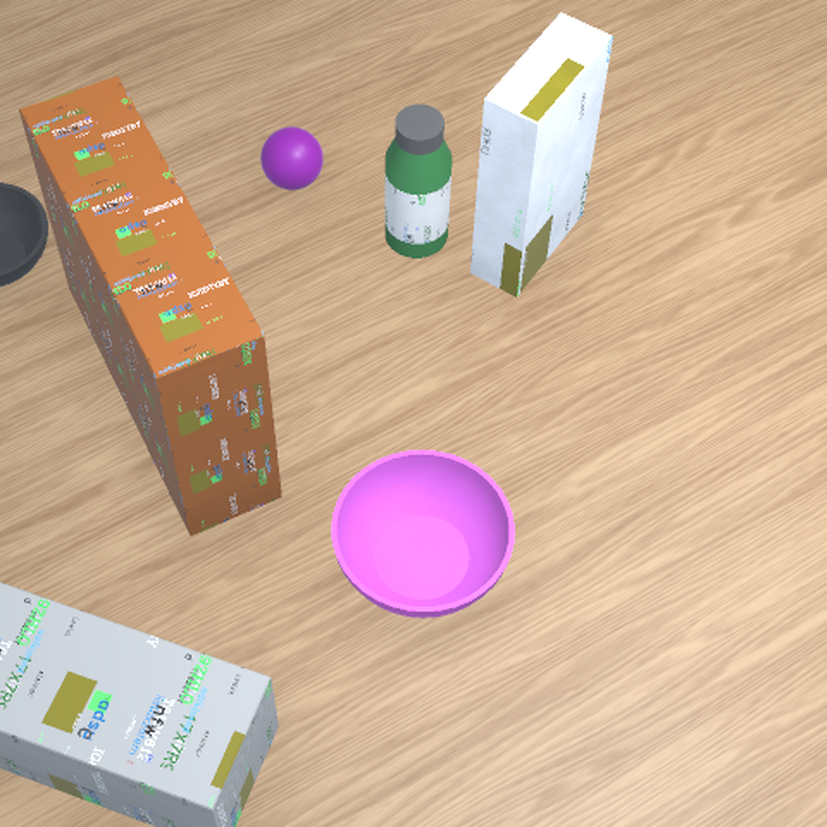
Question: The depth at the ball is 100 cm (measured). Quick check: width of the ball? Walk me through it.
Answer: Distance = 100.0 cm, as given
Endpoints: (261, 158), (323, 158)
Span in pixels = 323 - 261 = 62 px
Focal length ≈ 1520 px
Actual span = distance × span in pixels / focal length = 100.0 × 62 / 1520 = 4.1 cm
